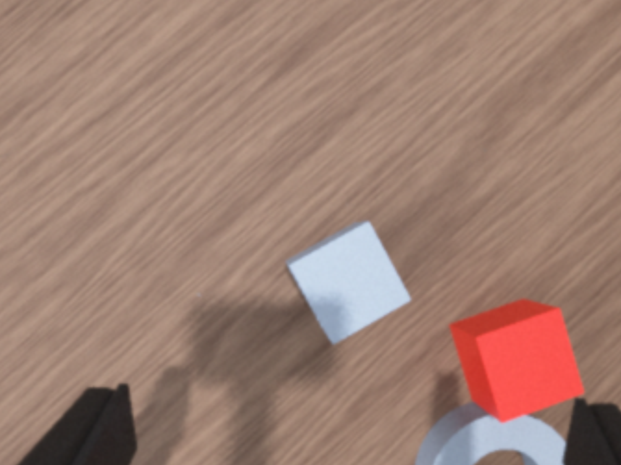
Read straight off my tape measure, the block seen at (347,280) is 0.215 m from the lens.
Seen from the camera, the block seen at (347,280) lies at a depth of 0.215 m.
